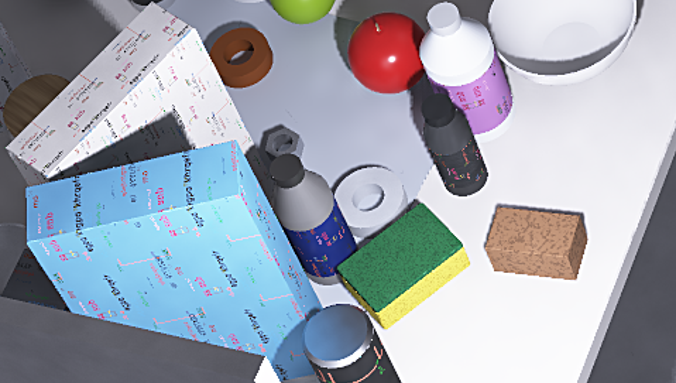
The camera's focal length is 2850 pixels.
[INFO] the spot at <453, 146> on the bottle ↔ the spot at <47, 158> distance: 0.4 m
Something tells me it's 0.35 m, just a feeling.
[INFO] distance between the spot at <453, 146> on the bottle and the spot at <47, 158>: 0.4 m
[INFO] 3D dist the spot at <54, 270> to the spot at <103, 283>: 0.05 m
